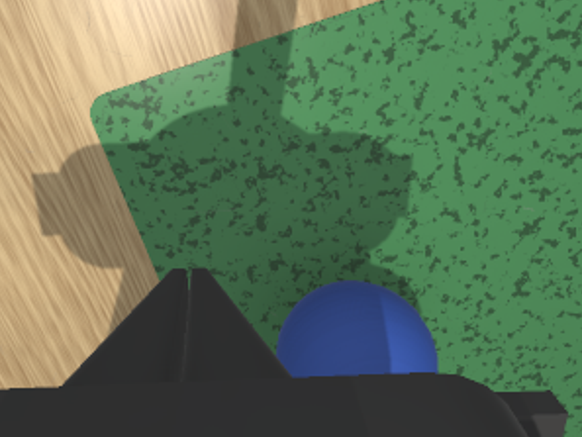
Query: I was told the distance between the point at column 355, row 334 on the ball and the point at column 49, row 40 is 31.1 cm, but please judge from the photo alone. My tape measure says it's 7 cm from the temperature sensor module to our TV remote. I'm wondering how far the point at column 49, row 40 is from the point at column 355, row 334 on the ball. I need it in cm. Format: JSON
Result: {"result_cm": 16.1}
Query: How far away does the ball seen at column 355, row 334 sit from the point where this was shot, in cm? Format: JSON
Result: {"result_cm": 22}
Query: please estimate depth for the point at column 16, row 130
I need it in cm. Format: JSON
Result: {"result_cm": 21.7}
